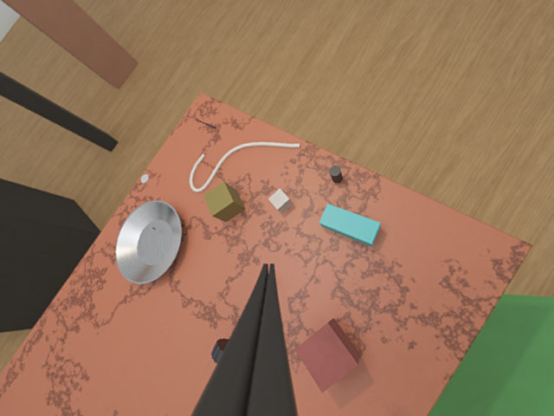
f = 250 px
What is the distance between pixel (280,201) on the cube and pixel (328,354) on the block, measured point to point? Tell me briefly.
I get 219 mm.
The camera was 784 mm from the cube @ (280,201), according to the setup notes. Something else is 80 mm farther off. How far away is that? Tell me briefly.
That would be 864 mm.
